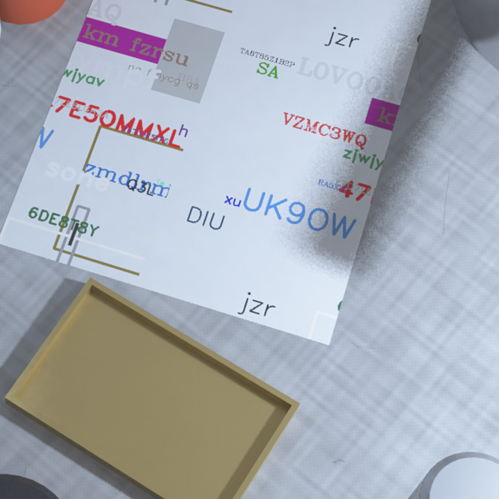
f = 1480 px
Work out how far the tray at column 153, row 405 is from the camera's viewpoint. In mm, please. 863 mm.
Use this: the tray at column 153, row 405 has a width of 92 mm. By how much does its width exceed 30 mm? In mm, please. It works out to 62 mm.
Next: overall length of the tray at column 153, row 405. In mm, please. 145 mm.
